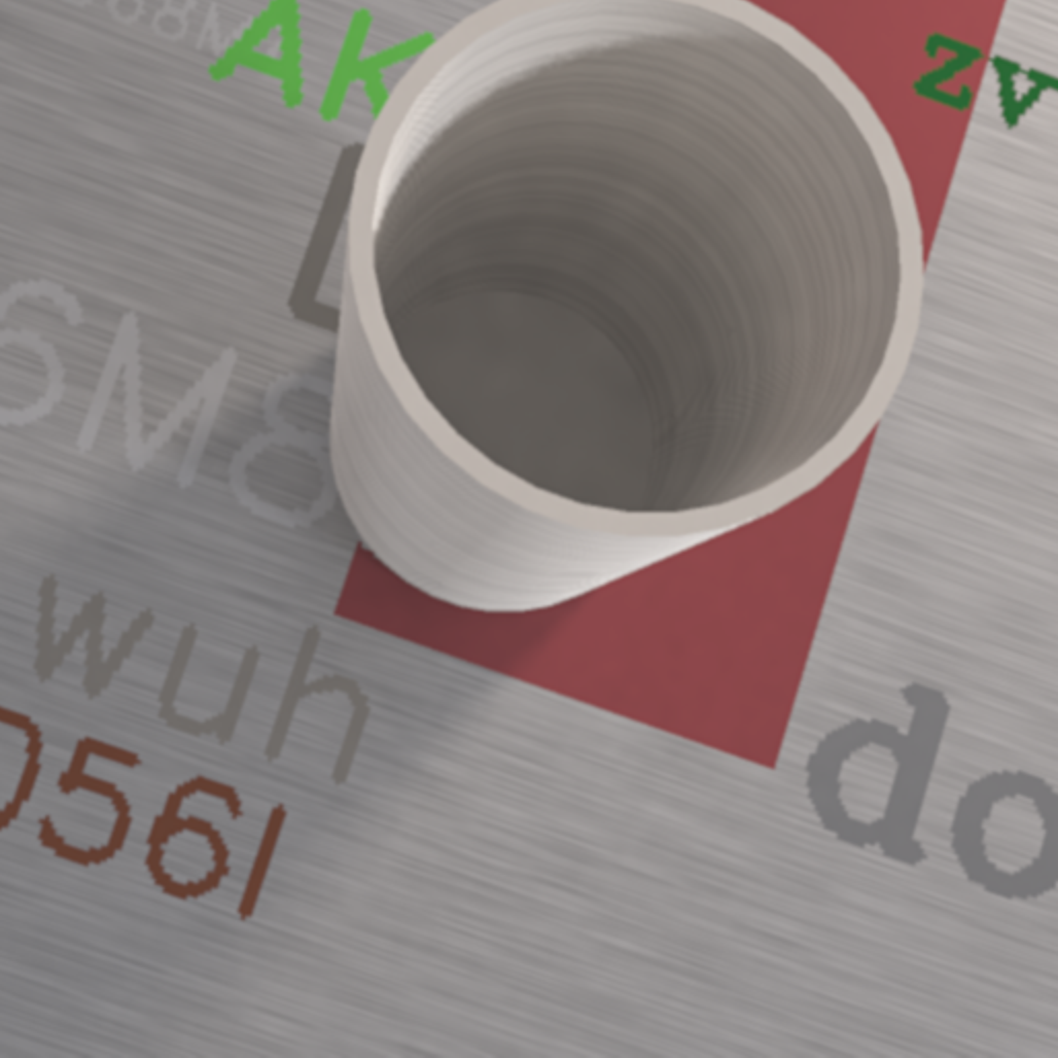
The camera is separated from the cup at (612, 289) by 57 centimetres.
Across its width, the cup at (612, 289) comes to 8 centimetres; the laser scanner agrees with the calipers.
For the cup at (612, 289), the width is 8 centimetres.
